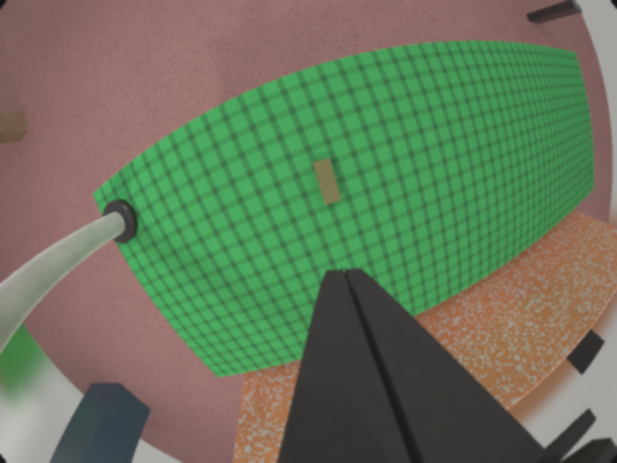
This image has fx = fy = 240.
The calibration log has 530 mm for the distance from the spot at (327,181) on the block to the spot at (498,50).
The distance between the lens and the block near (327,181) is 370 mm.
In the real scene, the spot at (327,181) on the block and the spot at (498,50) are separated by 530 mm, point to point.
